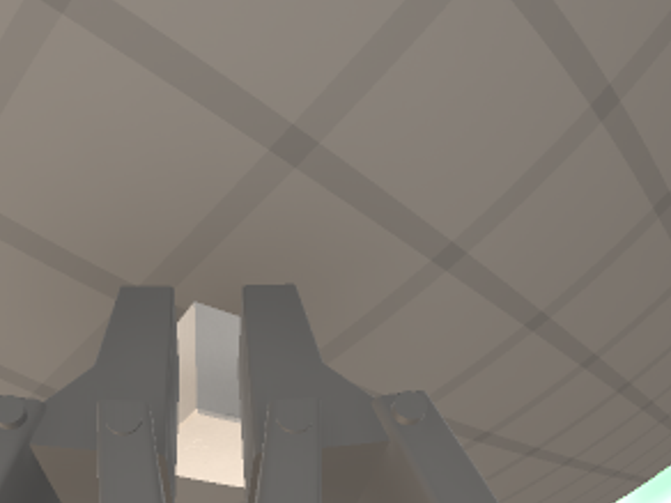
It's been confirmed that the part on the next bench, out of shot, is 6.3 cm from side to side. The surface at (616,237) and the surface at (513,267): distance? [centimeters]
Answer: 3.2 cm
